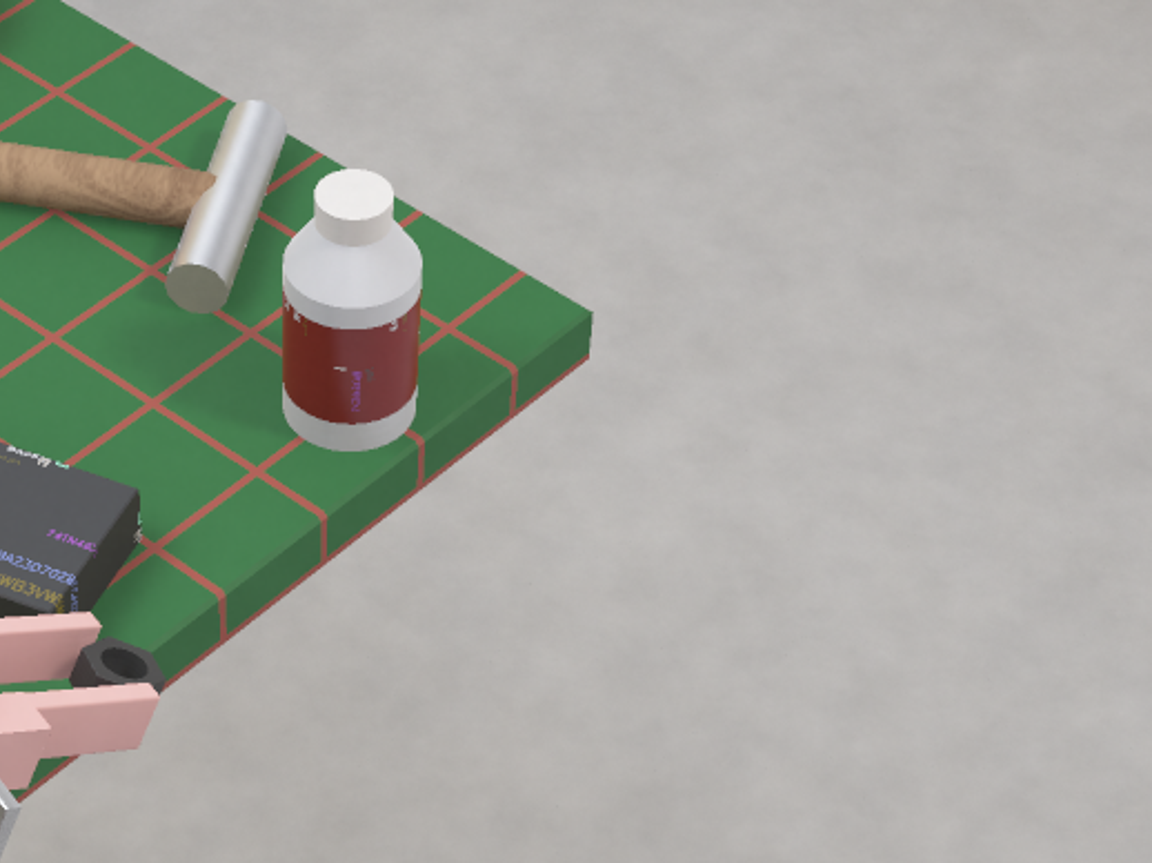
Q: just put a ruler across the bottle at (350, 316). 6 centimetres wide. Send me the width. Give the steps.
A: Real size = 6.0 cm, as given
No estimate is needed, so the answer is 6.0 cm.
